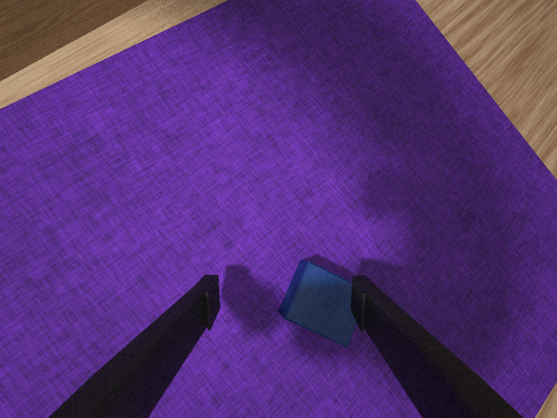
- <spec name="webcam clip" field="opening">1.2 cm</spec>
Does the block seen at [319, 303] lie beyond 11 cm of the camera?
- Yes.
